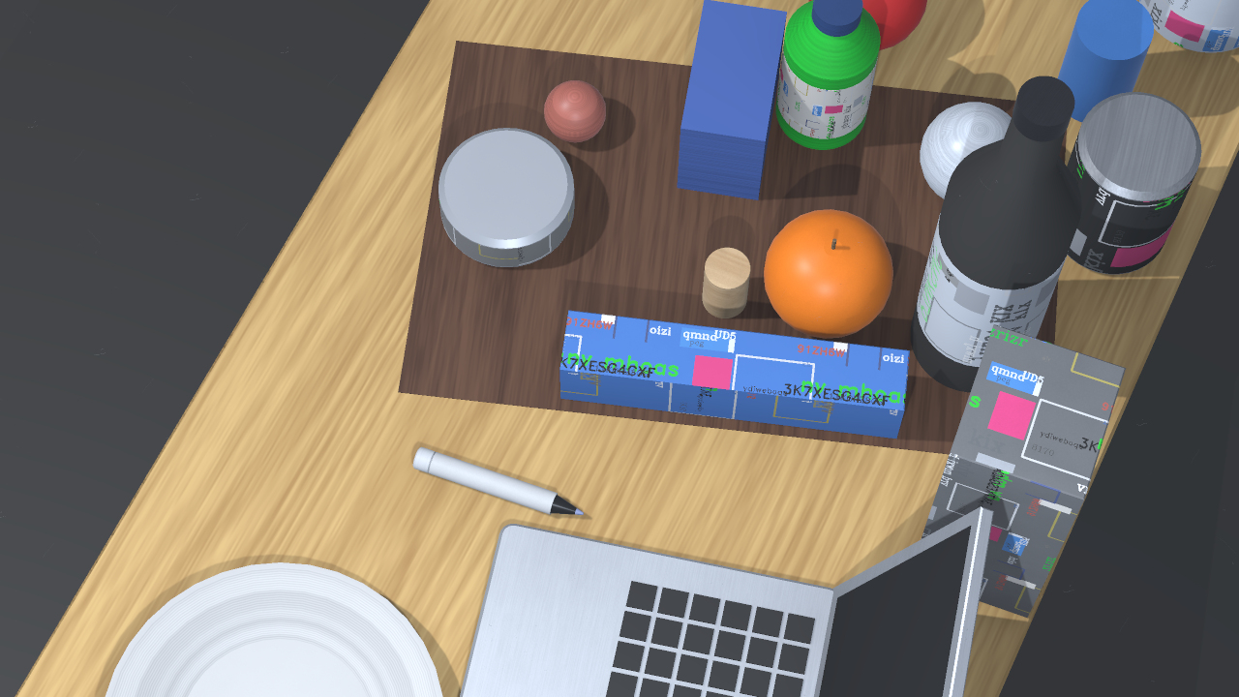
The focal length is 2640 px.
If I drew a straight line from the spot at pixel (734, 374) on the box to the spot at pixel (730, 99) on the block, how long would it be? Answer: ~0.17 m.
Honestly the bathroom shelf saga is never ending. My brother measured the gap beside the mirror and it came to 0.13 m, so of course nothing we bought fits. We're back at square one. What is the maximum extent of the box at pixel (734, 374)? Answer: ~0.21 m.
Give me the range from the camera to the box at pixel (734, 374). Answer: ~1.59 m.
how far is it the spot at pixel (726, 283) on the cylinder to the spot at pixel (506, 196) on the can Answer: ~0.15 m.
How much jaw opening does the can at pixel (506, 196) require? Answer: ~0.08 m.
